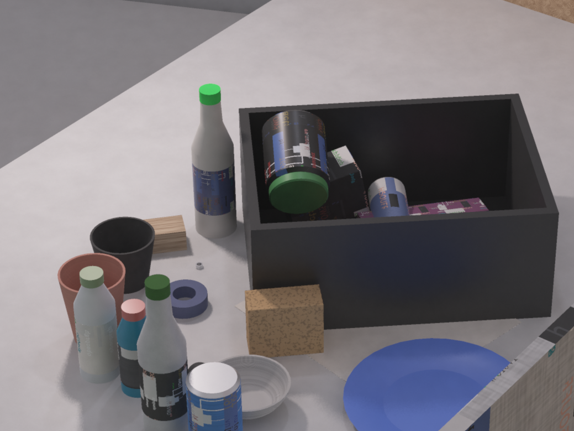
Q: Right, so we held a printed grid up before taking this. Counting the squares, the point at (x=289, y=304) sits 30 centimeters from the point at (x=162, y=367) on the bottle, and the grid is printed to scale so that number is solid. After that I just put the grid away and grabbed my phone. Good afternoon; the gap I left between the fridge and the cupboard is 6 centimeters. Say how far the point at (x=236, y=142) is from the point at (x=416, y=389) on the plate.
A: About 82 centimeters
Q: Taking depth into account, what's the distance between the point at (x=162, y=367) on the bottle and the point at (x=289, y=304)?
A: 30 centimeters
